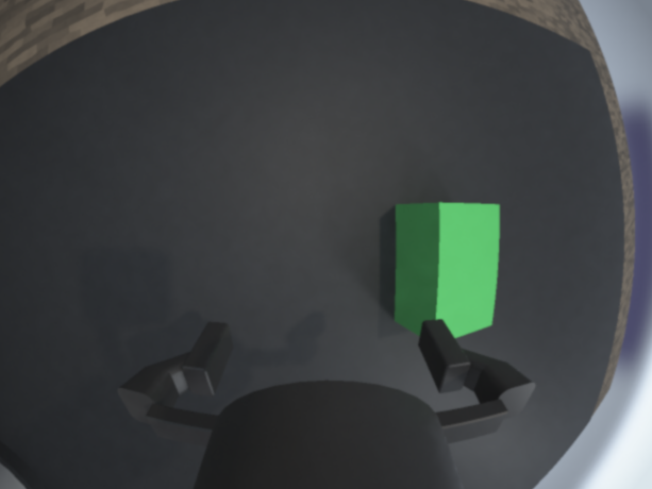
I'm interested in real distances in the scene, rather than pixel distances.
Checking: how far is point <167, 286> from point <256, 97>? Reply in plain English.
~11.9 centimeters
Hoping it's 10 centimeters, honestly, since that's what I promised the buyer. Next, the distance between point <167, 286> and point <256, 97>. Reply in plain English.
Close to 11.9 centimeters.
